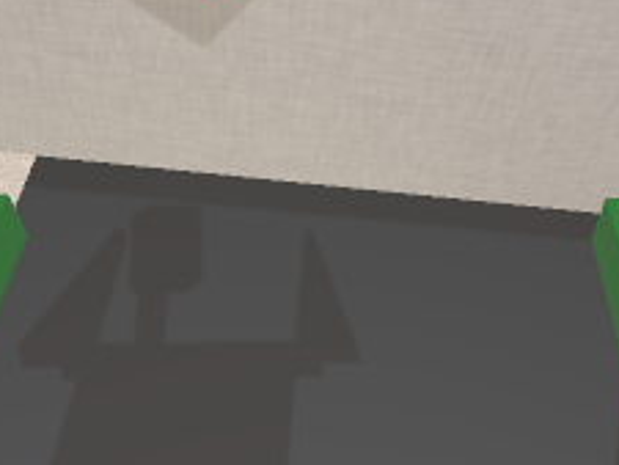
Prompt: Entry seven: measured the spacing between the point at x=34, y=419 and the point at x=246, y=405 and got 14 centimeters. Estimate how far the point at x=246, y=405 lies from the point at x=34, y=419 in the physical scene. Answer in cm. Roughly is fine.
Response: 14

